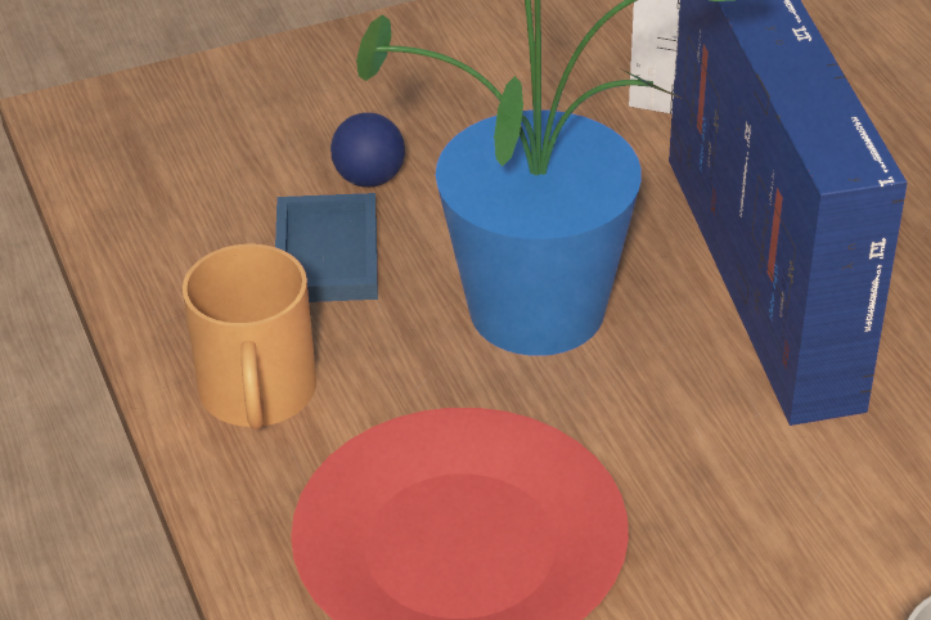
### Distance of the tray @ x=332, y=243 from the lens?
Roughly 149 cm

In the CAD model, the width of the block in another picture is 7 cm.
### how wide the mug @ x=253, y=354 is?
Roughly 8 cm

